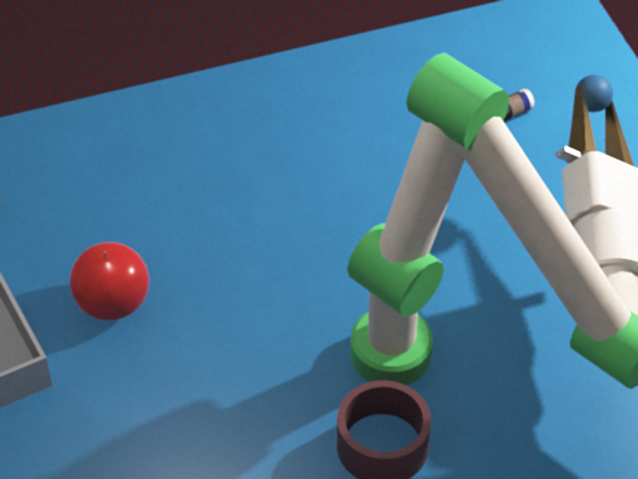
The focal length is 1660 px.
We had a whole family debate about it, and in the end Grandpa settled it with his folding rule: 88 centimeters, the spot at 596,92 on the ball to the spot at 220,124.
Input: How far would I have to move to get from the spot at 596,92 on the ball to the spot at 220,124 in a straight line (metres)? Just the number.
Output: 0.88
